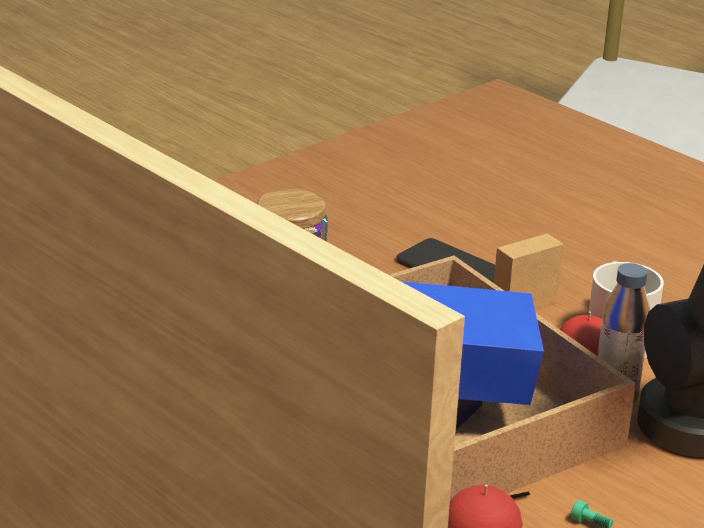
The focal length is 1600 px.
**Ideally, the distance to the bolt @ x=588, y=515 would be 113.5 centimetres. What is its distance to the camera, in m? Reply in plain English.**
That's 1.479 metres.

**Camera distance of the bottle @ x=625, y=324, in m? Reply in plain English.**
It's 1.615 metres away.

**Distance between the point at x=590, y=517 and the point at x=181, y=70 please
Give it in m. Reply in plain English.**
Somewhere around 2.872 metres.

